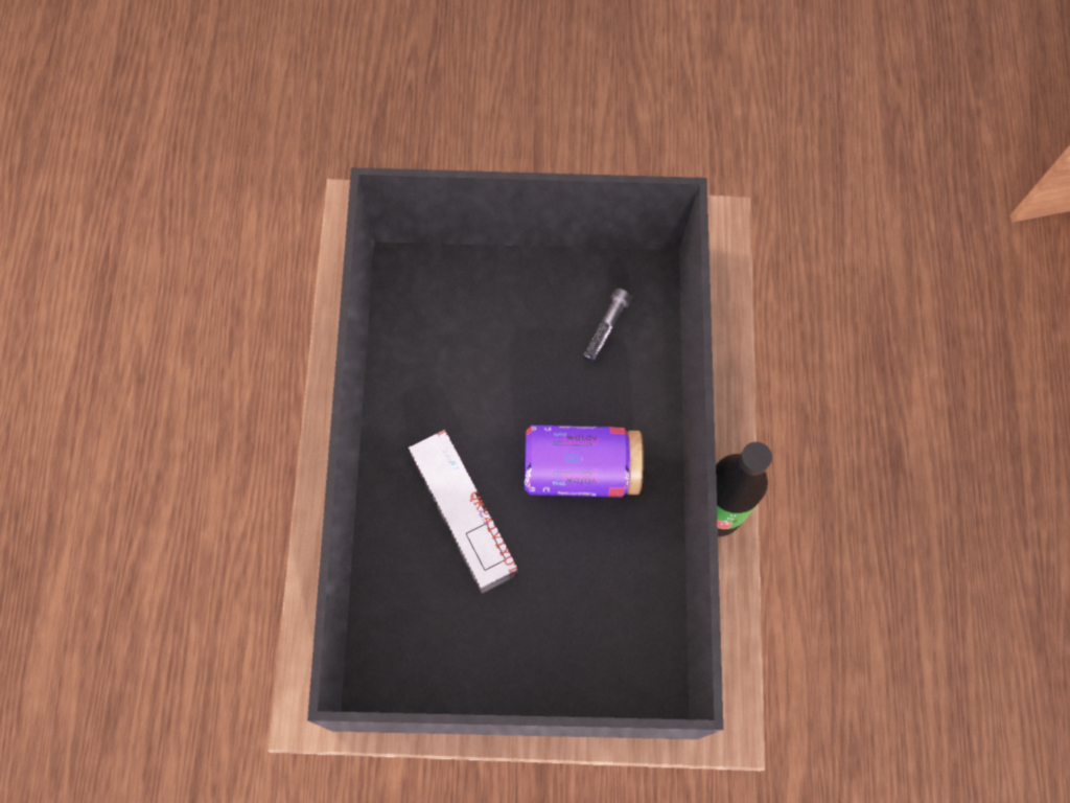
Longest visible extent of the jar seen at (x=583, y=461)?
It comes to about 0.13 m.
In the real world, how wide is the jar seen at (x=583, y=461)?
0.08 m or so.
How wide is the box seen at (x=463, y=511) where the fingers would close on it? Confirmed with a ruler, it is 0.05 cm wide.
Roughly 0.05 m. The 0.05 cm figure must have the wrong number or unit.
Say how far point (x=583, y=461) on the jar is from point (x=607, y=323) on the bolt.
About 0.2 m, straight-line.
